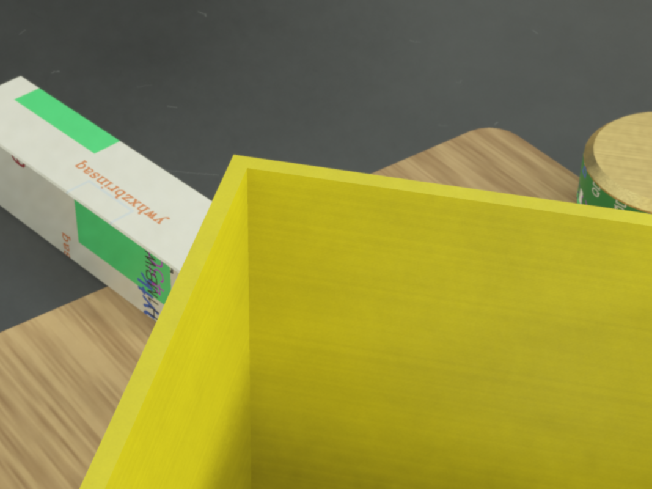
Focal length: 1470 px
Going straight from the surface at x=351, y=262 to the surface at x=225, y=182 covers 0.05 meters.
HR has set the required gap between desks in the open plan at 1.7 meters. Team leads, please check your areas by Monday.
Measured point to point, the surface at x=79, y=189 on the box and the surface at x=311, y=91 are 0.19 meters apart.
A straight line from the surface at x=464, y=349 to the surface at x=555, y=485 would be 0.07 meters long.
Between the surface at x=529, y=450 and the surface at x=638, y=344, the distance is 0.06 meters.
